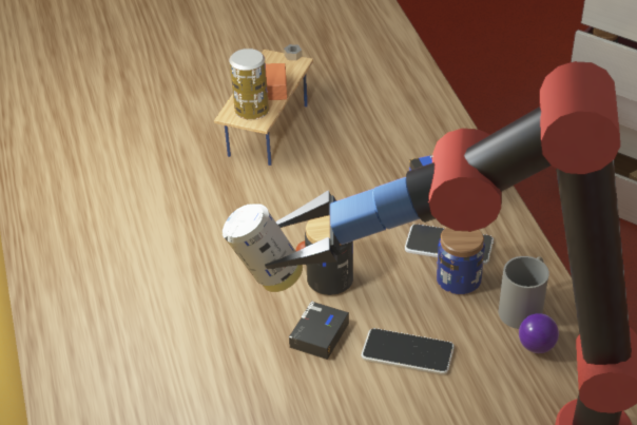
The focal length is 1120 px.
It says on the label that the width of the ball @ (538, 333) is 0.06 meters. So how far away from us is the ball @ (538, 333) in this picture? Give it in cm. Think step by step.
Physical span: about 6.0 cm, as given
Endpoints: (519, 333), (558, 333)
Apparent span = 558 - 519 = 39 px
Depth = focal length * physical span / apparent span = 1120 * 6.0 / 39 = 172.3 cm
